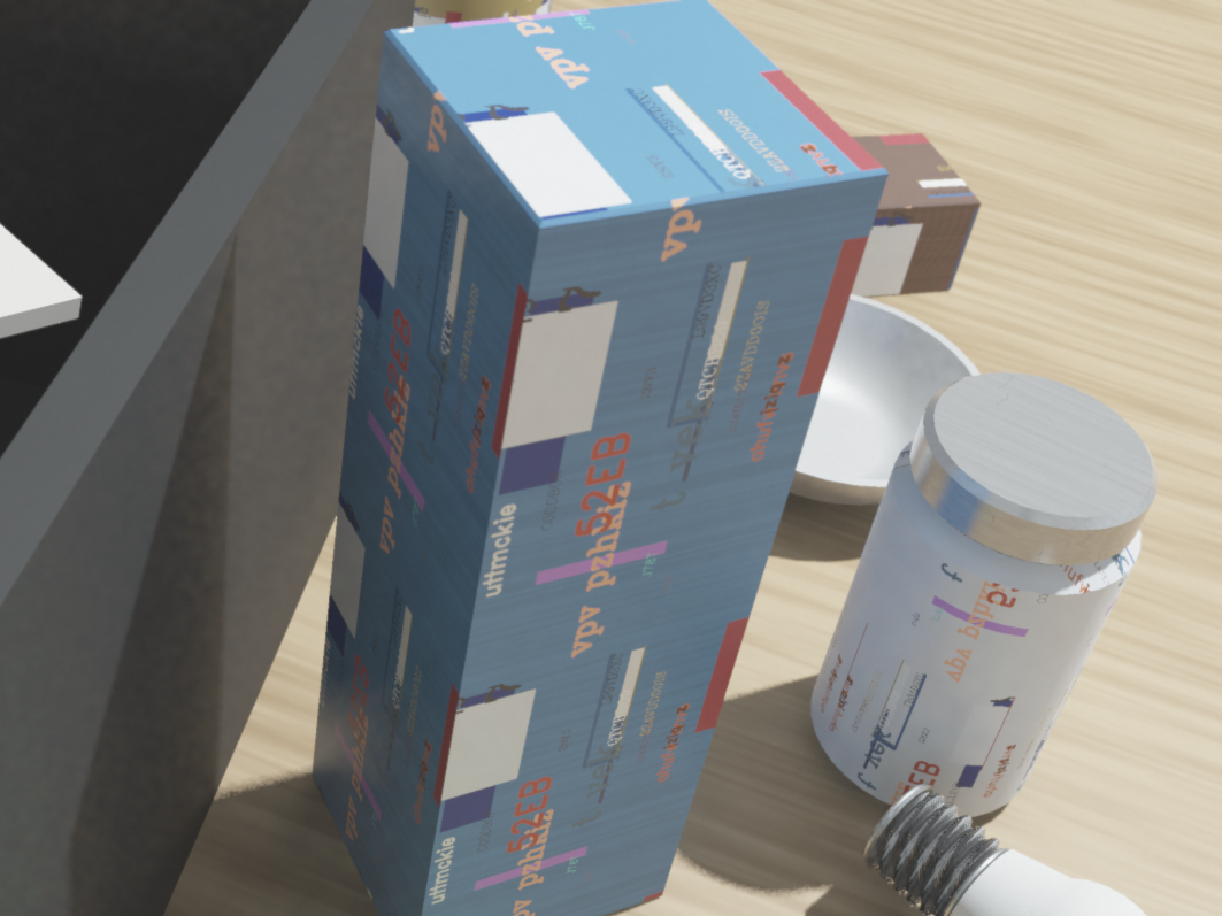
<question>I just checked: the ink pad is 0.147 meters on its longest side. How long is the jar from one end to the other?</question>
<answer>~0.115 meters</answer>
